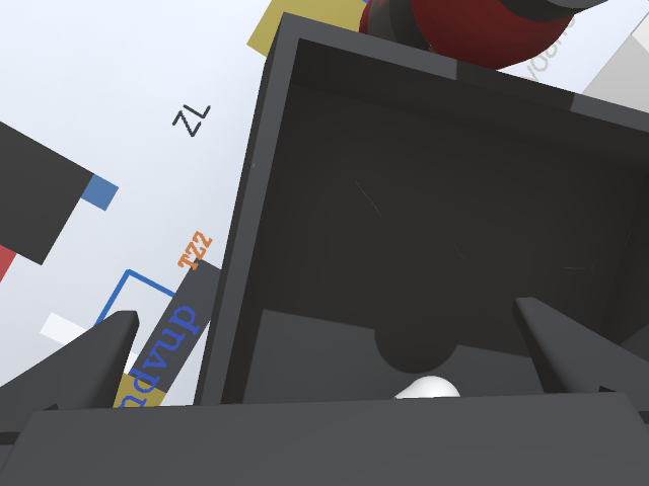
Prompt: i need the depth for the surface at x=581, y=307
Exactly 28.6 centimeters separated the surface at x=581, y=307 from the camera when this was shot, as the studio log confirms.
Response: 28.6 centimeters.

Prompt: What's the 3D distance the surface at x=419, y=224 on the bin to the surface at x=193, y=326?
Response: 11.2 centimeters.

